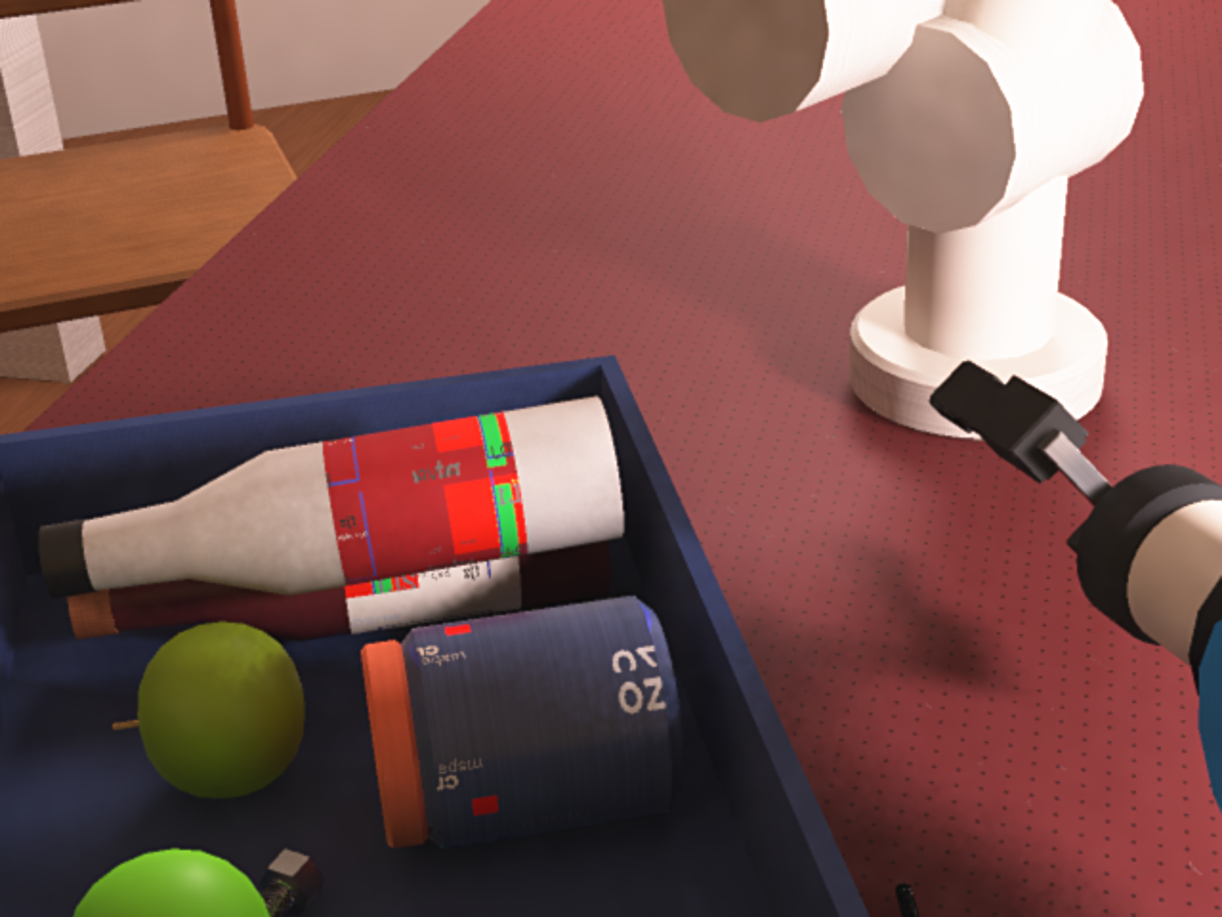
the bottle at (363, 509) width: 5.8 centimetres.
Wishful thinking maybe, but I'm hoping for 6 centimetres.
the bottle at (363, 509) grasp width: 5.8 centimetres.
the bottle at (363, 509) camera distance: 70.1 centimetres.
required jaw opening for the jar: 10.9 centimetres.
